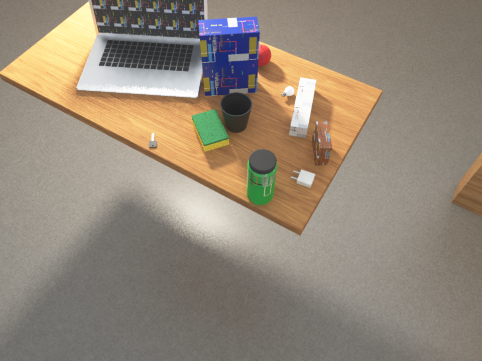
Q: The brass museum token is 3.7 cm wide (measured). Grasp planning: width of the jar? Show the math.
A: Distance from the camera ~ 97.0 cm
Opposite edges: (247, 176), (275, 177)
Size in the image = sqrt((275 - 247)**2 + (177 - 176)**2) = 28 px
Focal length ~ 440 px
True size = distance from the camera * size in the image / focal length = 97.0 * 28 / 440 = 6.2 cm
